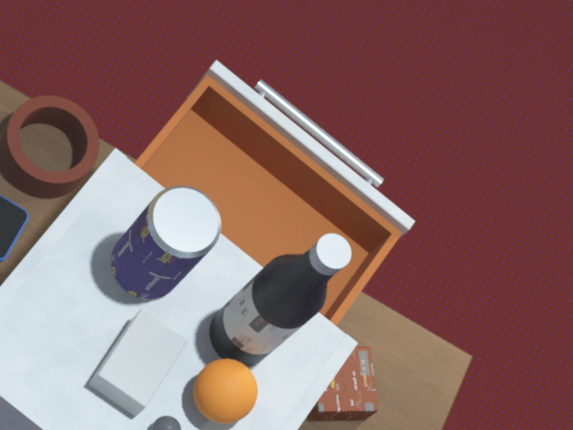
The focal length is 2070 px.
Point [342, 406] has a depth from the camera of 2.27 m.
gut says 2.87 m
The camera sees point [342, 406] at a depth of 2.27 m.
